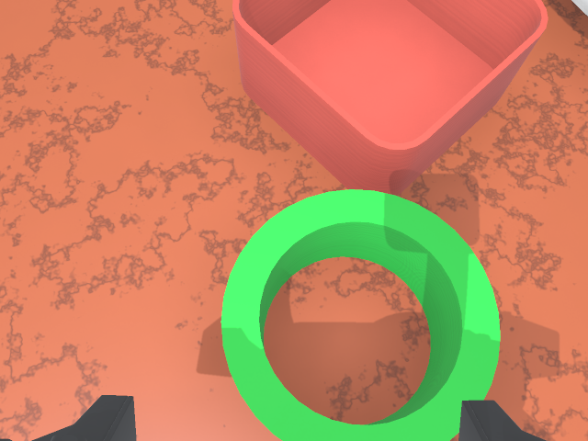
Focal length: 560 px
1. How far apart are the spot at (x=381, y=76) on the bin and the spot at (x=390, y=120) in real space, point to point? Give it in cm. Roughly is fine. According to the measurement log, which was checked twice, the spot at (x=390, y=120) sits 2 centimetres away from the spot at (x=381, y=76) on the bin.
2 centimetres
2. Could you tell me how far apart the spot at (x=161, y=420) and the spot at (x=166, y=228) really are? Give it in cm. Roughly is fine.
6 centimetres
